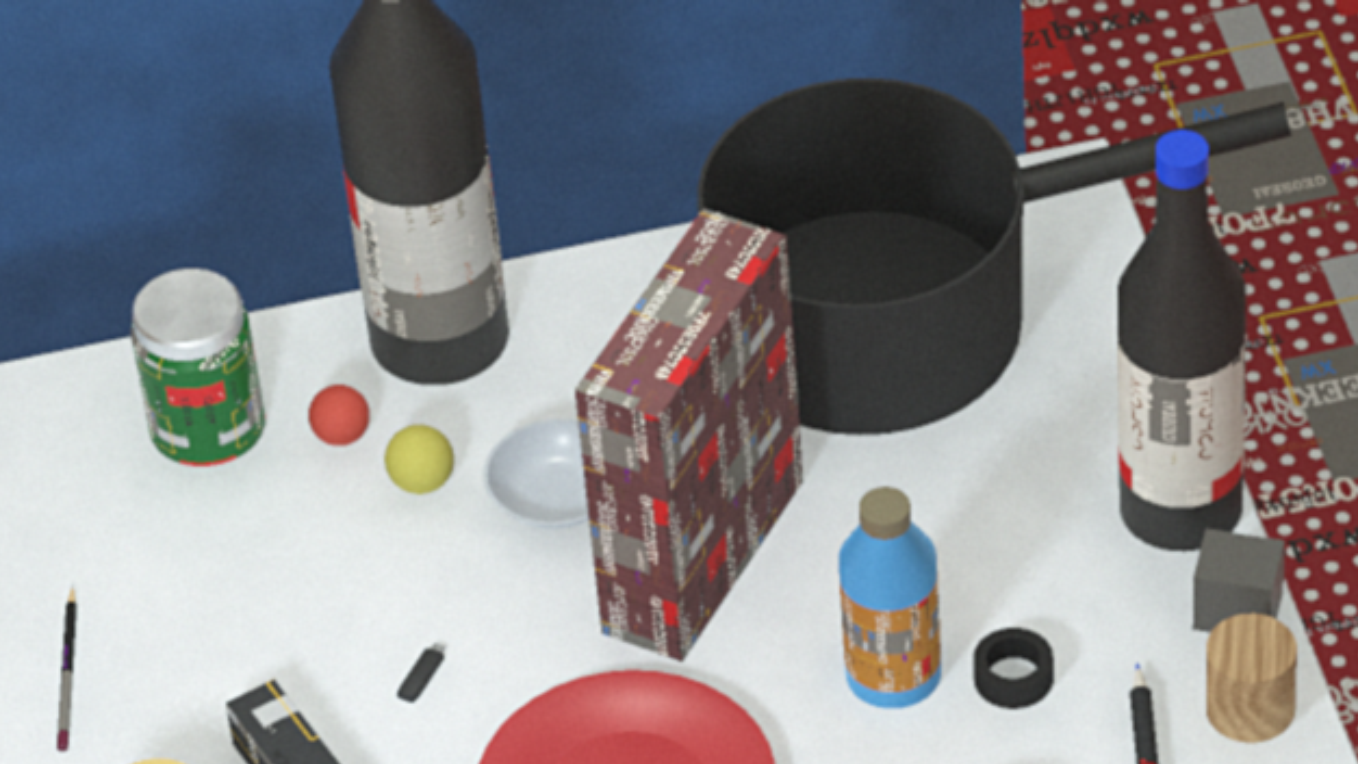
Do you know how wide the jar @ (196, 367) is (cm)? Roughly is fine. 7
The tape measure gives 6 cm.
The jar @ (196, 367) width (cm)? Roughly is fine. 6
